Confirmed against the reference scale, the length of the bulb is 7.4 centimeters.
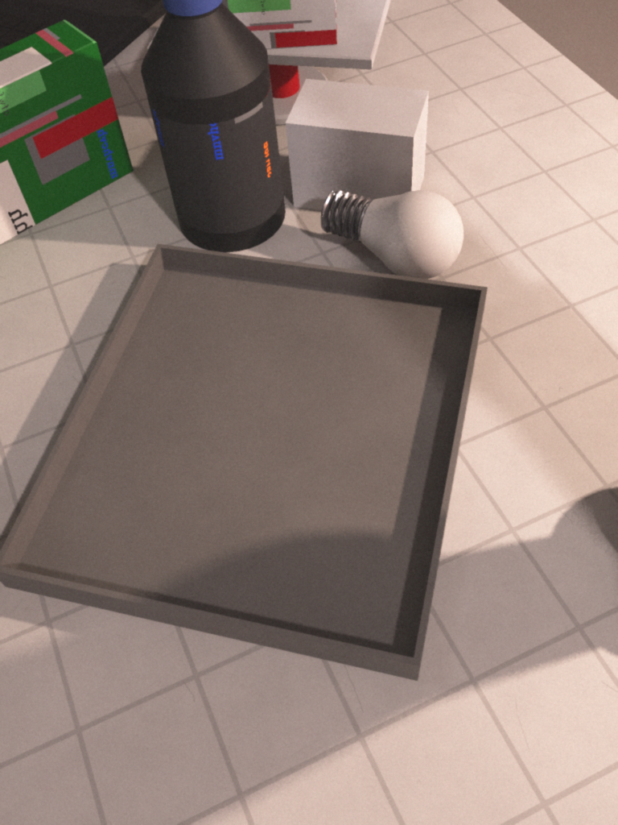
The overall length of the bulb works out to 7.4 centimeters.
